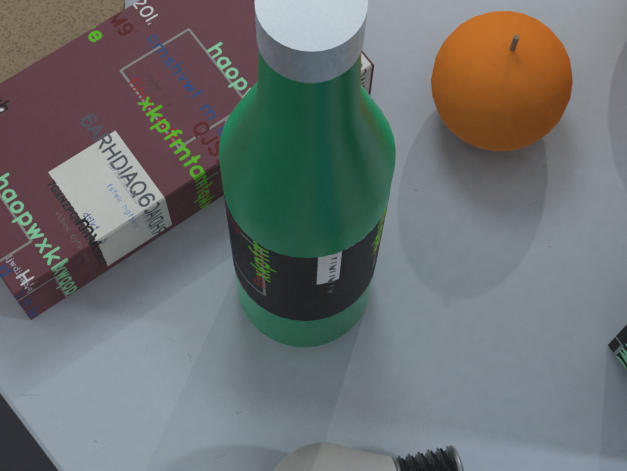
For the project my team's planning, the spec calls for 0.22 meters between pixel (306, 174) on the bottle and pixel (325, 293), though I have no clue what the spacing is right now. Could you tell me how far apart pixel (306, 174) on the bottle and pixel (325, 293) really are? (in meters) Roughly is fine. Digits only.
0.09
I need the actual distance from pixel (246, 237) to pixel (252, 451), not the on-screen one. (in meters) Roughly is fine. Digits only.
0.12
